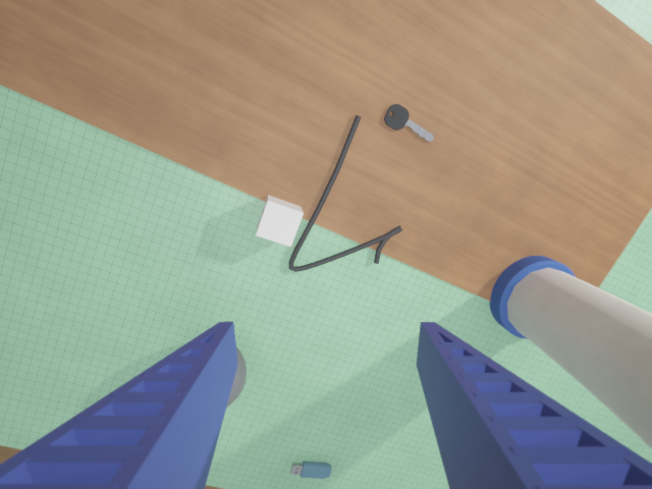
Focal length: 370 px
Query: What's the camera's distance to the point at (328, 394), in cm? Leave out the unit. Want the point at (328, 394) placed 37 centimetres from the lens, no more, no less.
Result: 40
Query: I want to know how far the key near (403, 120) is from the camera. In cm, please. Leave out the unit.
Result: 33
